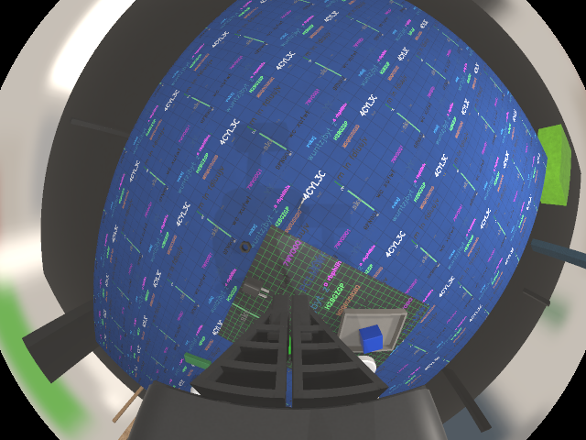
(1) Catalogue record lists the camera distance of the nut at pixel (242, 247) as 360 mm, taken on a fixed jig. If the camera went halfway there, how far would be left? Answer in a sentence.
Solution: Going by the figure you gave, it's 180 mm.
